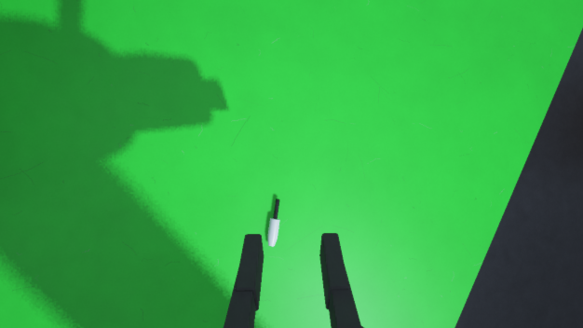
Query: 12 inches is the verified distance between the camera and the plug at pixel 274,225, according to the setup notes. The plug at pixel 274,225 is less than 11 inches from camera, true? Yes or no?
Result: No.
